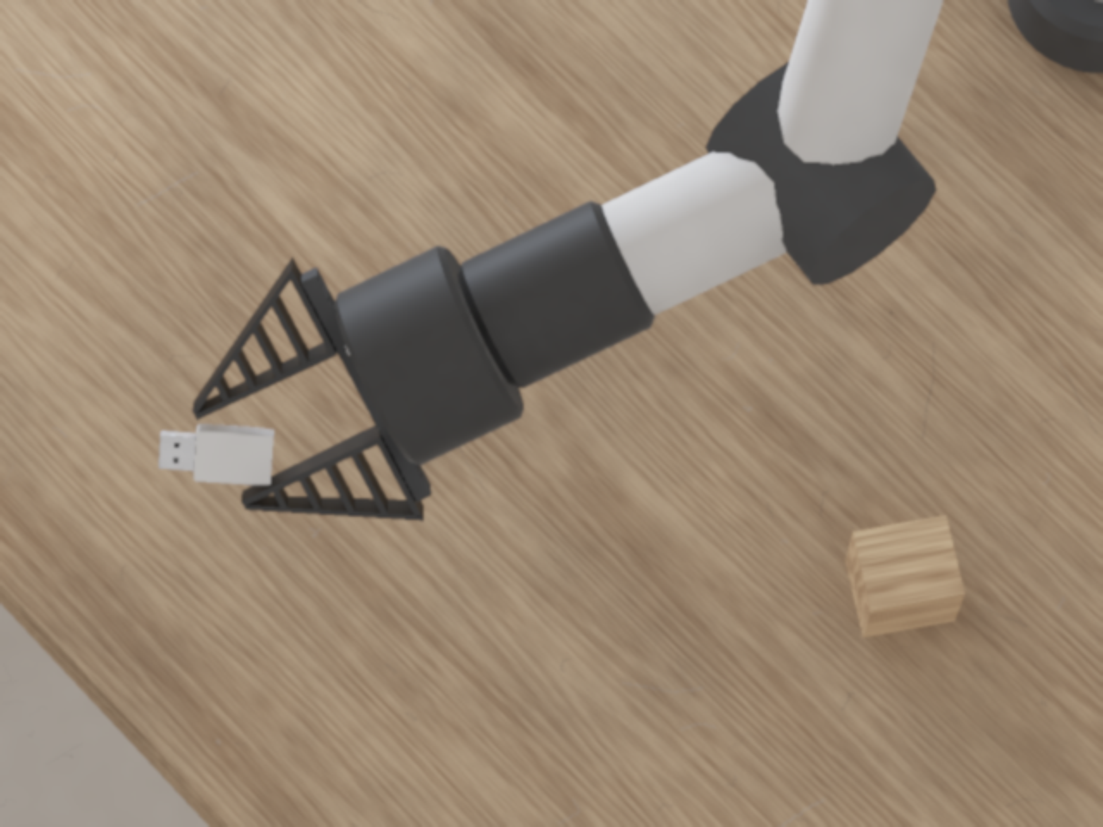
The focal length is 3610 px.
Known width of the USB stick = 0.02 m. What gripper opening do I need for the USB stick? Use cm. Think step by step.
Real span = 2.0 cm, as given
So the width is 2.0 cm.
